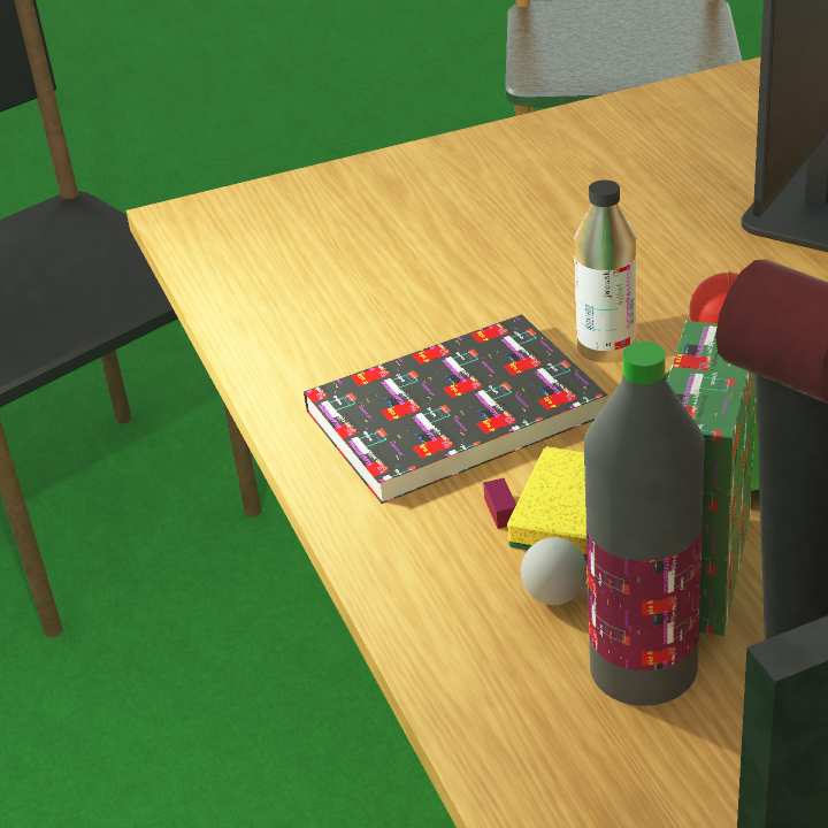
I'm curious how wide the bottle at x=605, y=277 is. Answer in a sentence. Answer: I'd say 0.06 meters.
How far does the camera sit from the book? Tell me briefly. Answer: 1.57 meters or so.
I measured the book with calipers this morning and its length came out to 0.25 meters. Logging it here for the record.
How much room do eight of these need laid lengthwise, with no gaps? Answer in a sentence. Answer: It works out to 2 meters.
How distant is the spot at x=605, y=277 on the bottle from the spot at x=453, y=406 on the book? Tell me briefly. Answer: 0.2 meters
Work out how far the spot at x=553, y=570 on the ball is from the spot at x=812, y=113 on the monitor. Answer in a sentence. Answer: I get 0.63 meters.
